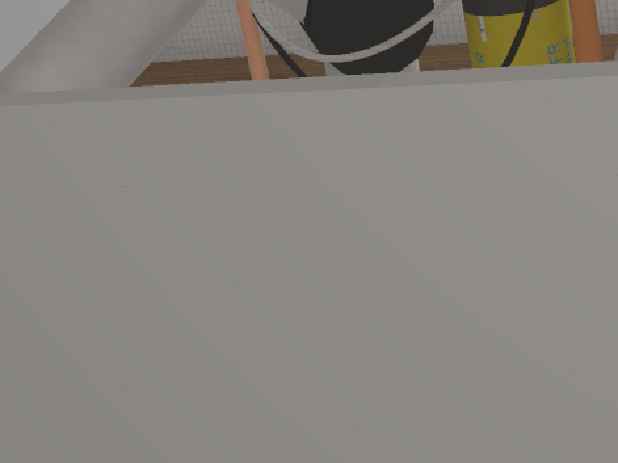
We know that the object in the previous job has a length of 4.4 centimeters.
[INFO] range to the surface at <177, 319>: 81.5 centimeters
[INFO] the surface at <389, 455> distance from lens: 79.3 centimeters
